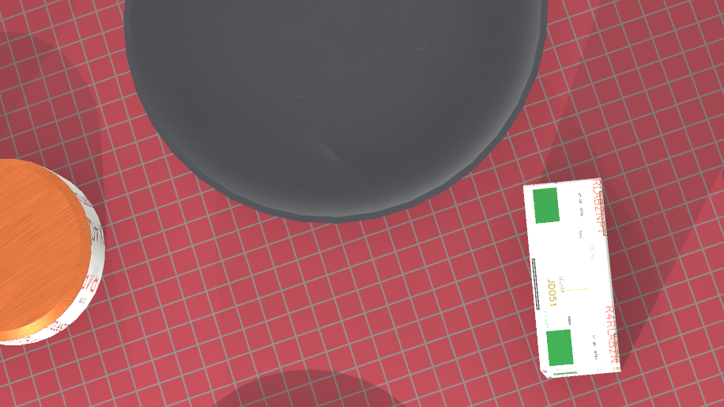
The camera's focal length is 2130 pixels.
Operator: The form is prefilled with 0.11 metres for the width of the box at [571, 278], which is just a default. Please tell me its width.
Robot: 0.034 metres
